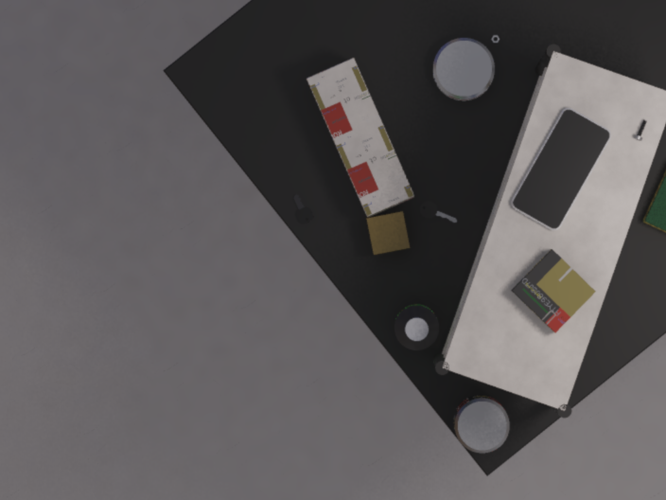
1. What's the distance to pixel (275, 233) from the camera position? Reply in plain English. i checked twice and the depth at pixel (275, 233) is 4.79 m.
Depth: 4.79 m.
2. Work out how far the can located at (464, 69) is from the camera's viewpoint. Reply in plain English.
That's 3.89 m.
